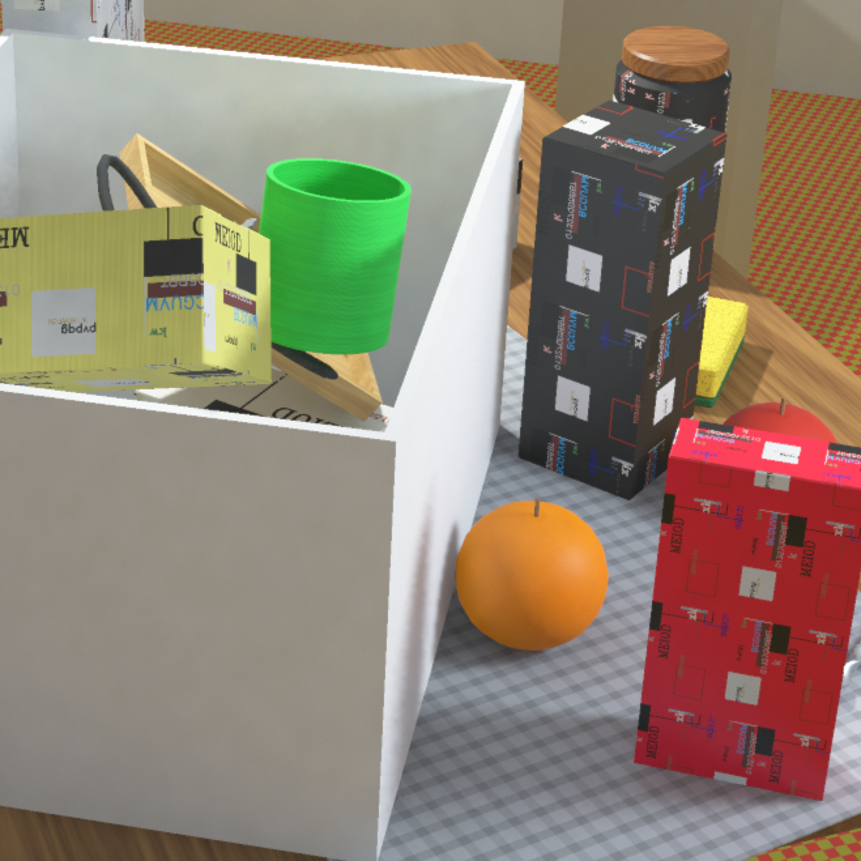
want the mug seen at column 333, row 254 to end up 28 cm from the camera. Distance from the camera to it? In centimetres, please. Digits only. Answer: 106.4
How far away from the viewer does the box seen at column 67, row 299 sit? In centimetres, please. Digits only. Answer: 98.4
